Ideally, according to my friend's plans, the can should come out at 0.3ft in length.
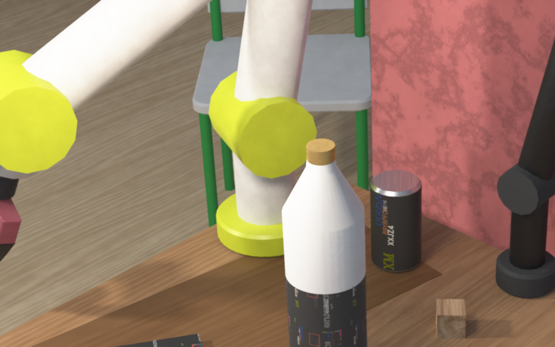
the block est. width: 0.1ft
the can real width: 0.2ft
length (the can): 0.4ft
